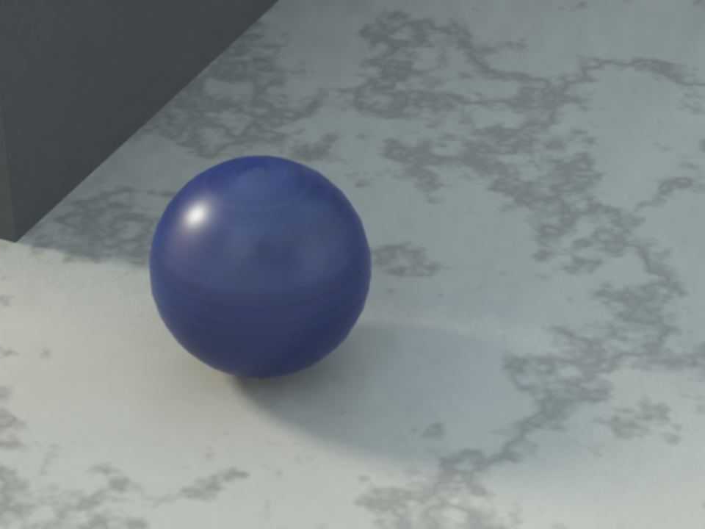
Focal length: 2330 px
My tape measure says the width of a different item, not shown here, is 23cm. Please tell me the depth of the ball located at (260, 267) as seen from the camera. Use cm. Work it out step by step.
True size ≈ 4.2 cm
Endpoints: (149, 266), (370, 266)
Apparent size = 370 − 149 = 221 px
Distance = focal length × true size ÷ apparent size = 2330 × 4.2 ÷ 221 = 44.3 cm
